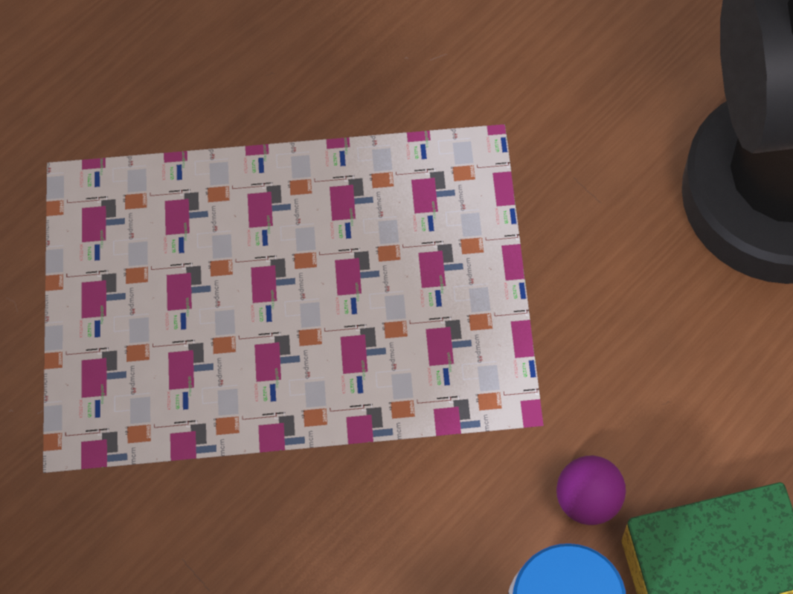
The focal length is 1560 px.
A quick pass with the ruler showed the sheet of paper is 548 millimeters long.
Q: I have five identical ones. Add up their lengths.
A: That comes to 2740 millimeters.
